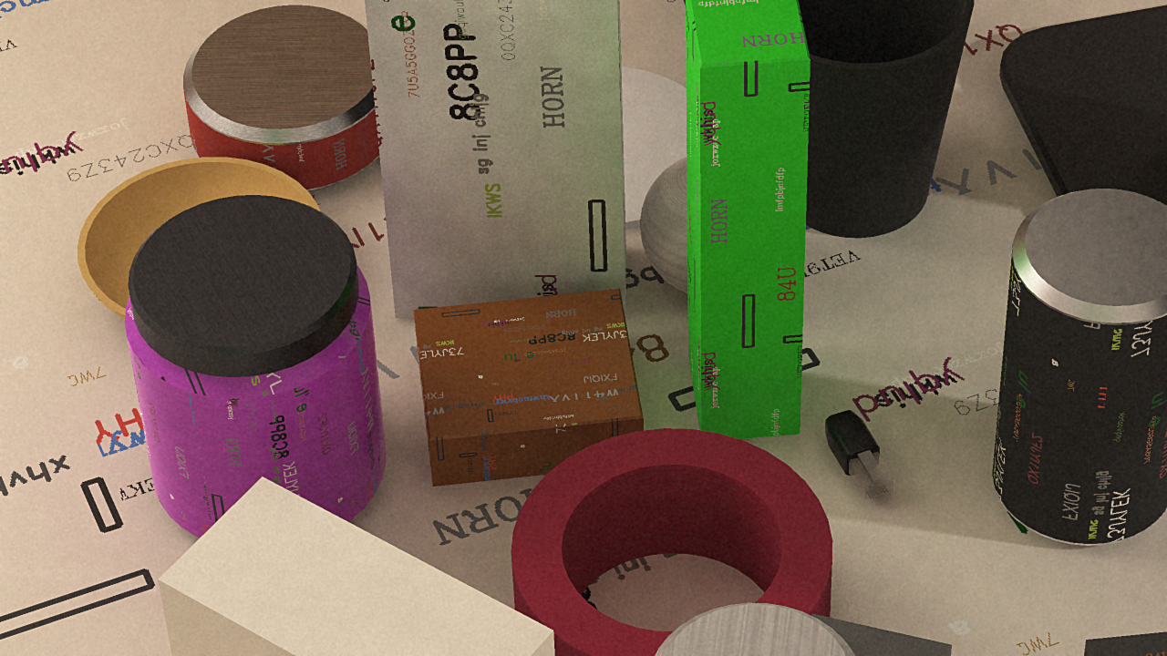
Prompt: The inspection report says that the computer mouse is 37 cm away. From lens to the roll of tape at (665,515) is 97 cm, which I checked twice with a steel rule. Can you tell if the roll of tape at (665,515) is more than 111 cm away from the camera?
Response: No

